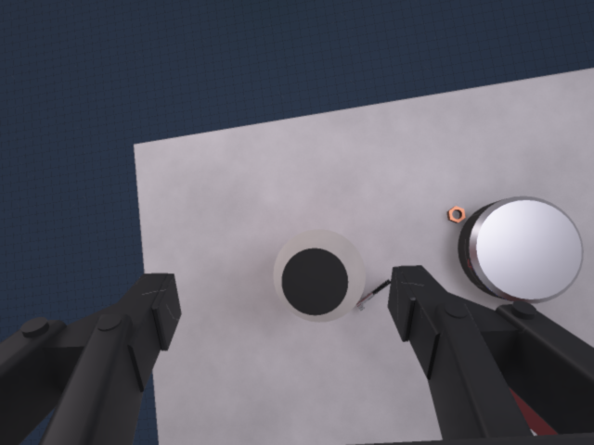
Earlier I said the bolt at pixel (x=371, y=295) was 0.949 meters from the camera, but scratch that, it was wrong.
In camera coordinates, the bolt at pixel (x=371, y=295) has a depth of 0.309 meters.
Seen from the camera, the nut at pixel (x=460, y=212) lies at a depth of 0.312 meters.
